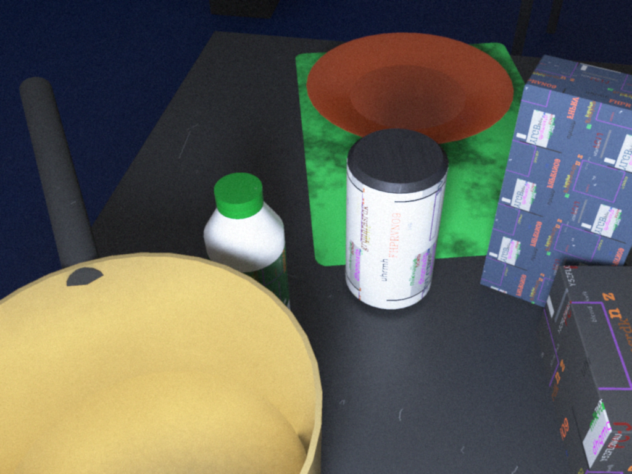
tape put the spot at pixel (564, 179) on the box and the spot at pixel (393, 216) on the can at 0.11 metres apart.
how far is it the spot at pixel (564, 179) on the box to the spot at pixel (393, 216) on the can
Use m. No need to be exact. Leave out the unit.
0.11
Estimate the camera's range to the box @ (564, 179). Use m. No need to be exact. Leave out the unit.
0.43
